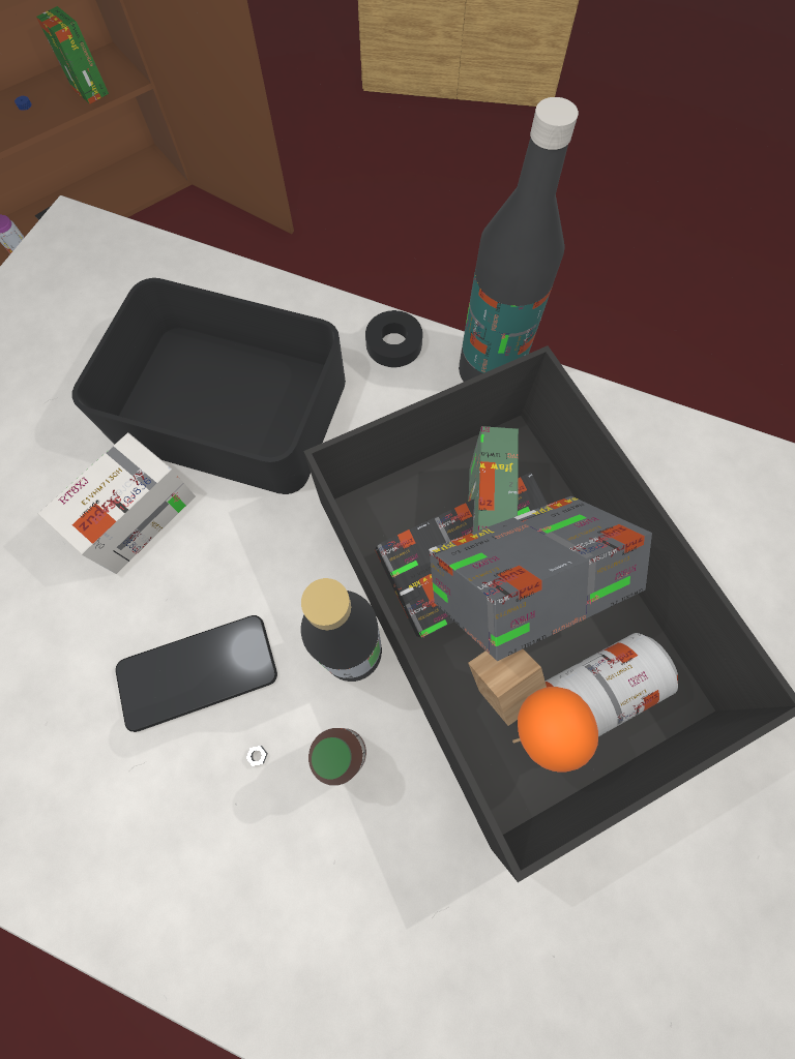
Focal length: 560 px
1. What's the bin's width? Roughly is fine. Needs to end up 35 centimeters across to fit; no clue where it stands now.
26 centimeters
